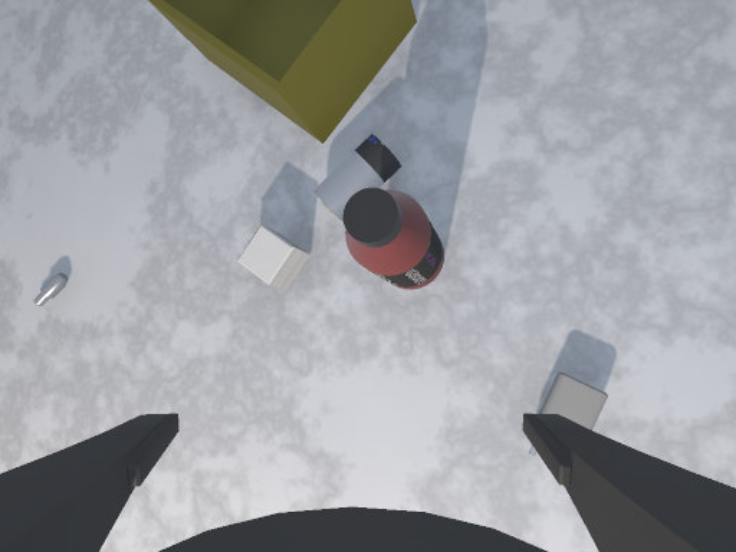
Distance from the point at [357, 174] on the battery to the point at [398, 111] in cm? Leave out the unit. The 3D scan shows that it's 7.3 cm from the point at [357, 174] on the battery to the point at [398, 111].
7.3
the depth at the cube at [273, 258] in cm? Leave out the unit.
36.9
